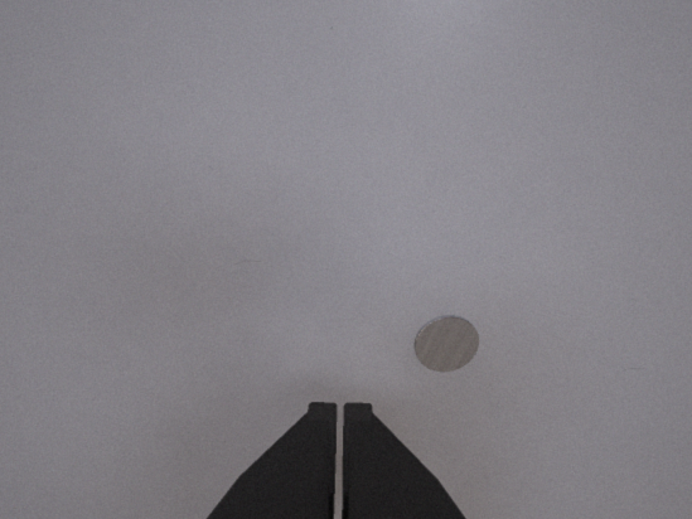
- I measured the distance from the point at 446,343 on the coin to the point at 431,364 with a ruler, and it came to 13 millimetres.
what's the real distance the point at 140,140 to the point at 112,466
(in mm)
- 167 millimetres.
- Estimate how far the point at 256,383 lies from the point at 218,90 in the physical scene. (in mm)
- 126 millimetres.
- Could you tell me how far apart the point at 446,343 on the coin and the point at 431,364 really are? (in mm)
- 13 millimetres.
